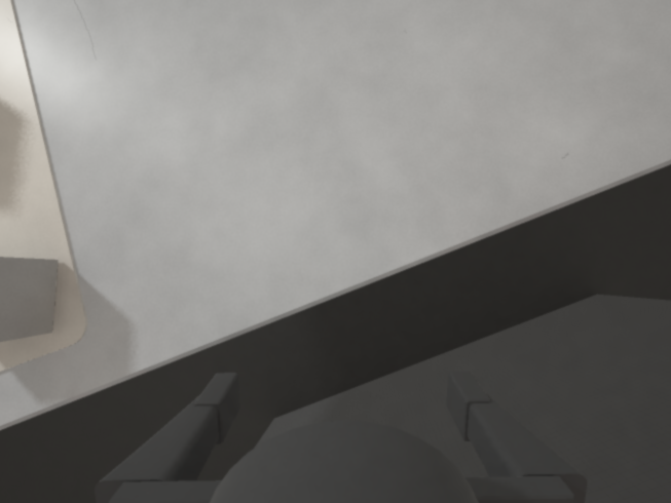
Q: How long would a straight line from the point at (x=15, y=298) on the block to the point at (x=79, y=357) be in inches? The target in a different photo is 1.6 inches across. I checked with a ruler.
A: Roughly 1.5 inches
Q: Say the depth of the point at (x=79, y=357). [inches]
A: Roughly 6.1 inches
